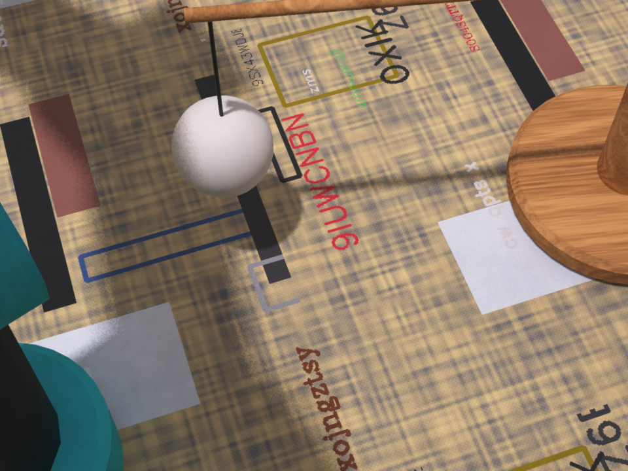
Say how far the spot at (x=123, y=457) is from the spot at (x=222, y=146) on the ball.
12.3 cm
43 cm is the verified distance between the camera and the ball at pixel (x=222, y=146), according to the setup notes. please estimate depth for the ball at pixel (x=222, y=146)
43 cm
